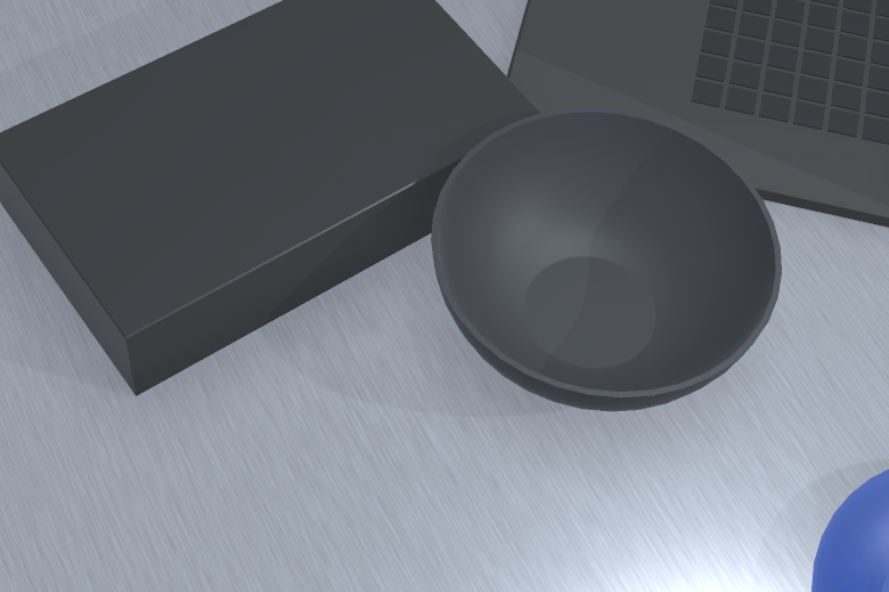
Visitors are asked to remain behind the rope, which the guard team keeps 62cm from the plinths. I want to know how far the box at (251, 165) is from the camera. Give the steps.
Actual span ~ 24.6 cm
Edges: (50, 273), (472, 40)
Span in the image = sqrt((472 - 50)**2 + (273 - 40)**2) = 482 px
Focal length ~ 1640 px
Depth = focal length * actual span / span in the image = 1640 * 24.6 / 482 = 83.7 cm
